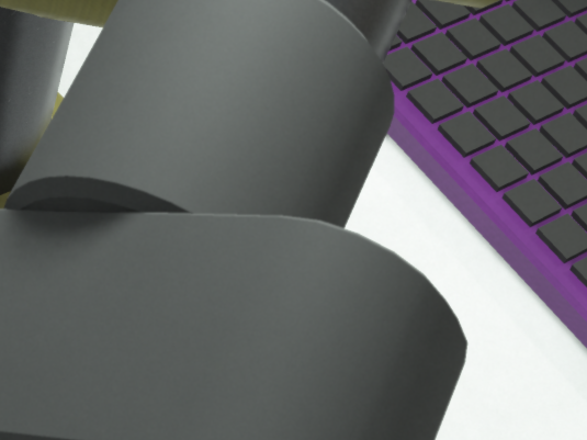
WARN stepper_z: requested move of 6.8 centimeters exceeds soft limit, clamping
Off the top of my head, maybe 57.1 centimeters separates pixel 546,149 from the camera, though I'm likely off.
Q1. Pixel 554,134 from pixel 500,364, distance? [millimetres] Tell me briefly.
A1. About 106 millimetres, straight-line.

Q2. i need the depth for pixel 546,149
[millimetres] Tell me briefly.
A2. About 780 millimetres.

